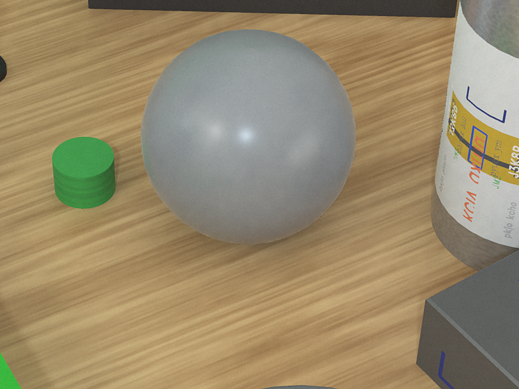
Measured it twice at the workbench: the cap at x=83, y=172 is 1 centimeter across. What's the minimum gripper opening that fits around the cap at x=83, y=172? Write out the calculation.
True size = 1.0 cm (as stated)
No estimate is needed, so the answer is 1.0 cm.
